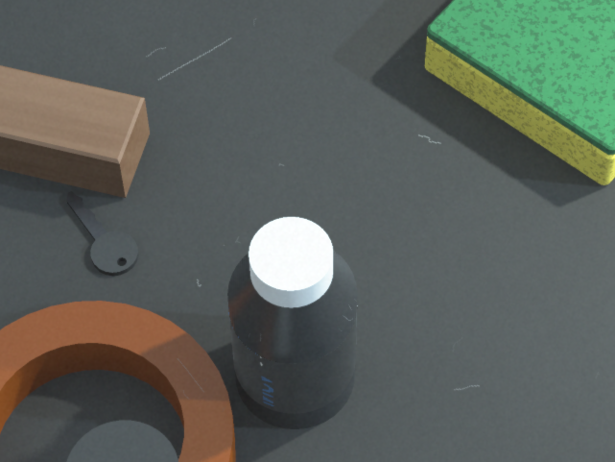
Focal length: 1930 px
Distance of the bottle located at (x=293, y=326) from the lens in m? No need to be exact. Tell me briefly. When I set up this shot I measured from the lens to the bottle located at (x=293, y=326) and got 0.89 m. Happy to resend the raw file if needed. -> Along the camera's viewing axis, the bottle located at (x=293, y=326) is 0.89 m out.
